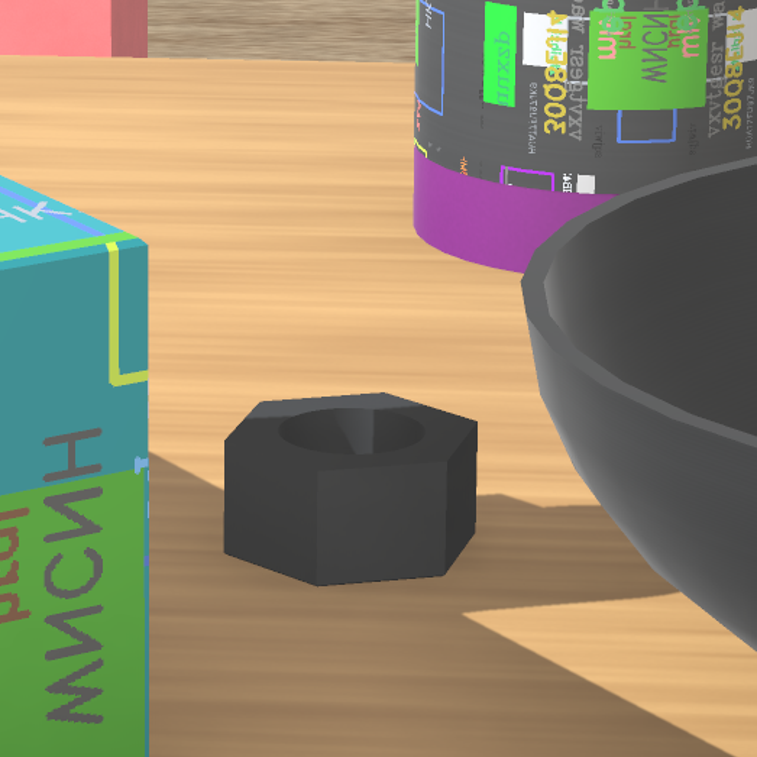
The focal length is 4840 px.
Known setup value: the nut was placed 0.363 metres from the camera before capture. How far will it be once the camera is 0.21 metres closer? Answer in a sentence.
Going by the figure you gave, it's 0.153 metres.

